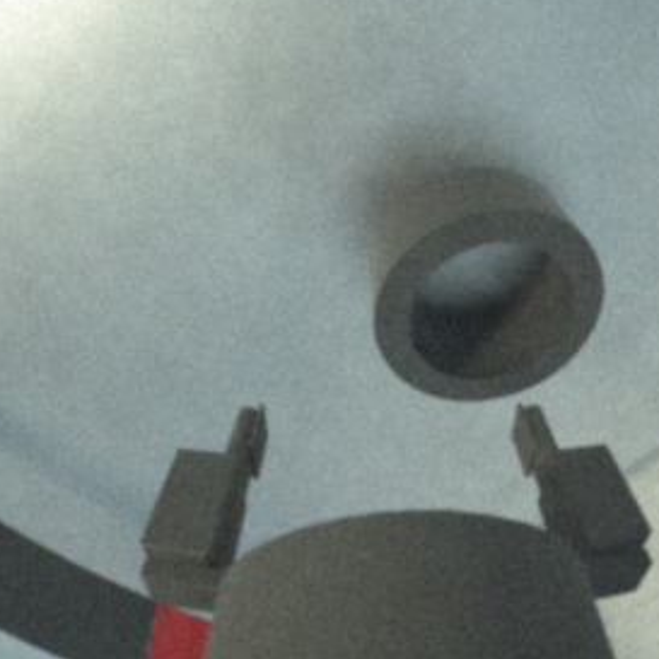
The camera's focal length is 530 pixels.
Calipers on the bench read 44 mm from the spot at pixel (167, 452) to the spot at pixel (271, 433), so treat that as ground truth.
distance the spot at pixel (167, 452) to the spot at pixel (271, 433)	44 mm
